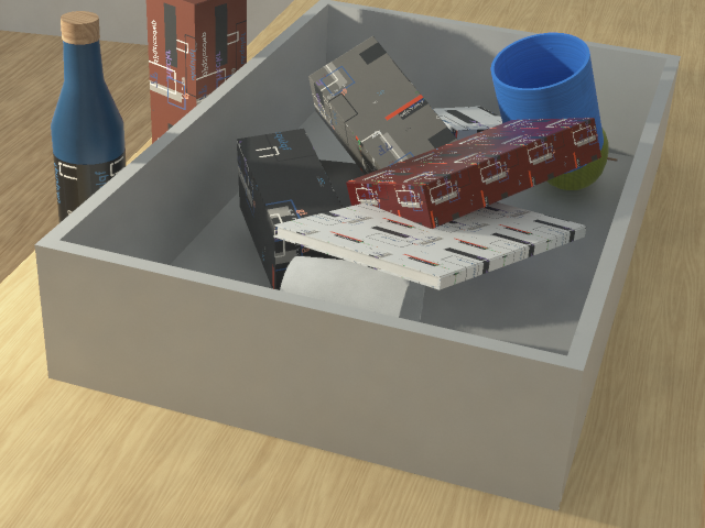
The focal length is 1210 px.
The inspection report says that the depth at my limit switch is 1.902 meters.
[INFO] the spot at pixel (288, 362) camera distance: 0.852 meters.
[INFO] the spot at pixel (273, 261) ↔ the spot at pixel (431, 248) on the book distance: 0.188 meters.
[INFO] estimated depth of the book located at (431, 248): 0.88 meters.
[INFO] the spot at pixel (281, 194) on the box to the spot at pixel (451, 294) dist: 0.174 meters.
